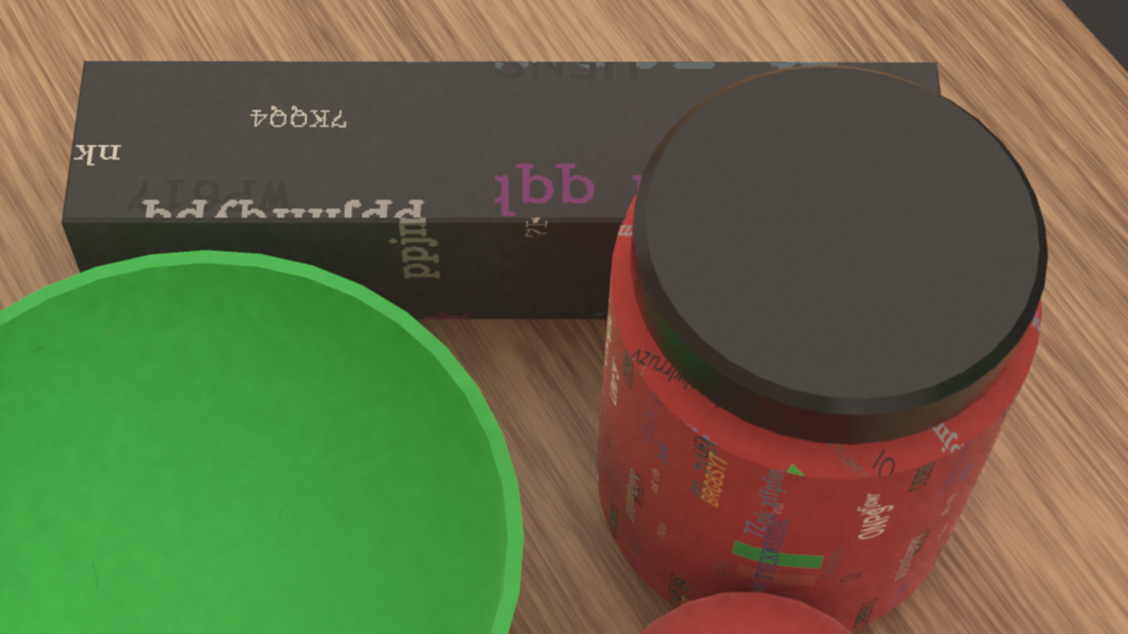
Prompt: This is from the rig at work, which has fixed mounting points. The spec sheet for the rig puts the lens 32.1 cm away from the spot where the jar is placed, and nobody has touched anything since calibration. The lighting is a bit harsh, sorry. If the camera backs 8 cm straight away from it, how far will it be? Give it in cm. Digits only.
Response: 40.1

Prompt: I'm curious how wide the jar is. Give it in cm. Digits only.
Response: 7.5

